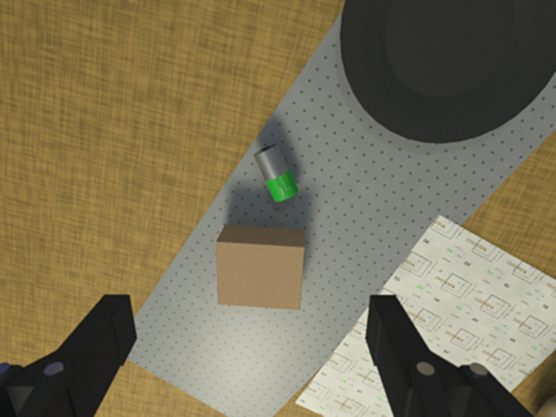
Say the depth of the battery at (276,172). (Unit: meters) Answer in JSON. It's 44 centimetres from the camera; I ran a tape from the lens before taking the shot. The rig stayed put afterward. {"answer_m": 0.44}
